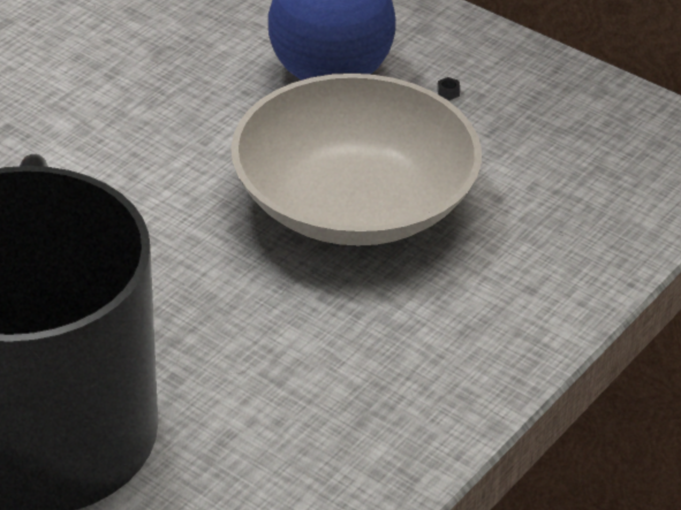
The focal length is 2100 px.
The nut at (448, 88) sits 94.2 centimeters from the camera.
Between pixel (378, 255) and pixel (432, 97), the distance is 7.9 centimeters.
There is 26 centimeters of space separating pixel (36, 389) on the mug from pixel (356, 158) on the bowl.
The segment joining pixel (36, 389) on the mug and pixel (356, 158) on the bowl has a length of 26 centimeters.
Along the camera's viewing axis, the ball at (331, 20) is 98.3 centimeters out.
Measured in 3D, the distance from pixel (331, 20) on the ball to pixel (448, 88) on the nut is 7.8 centimeters.
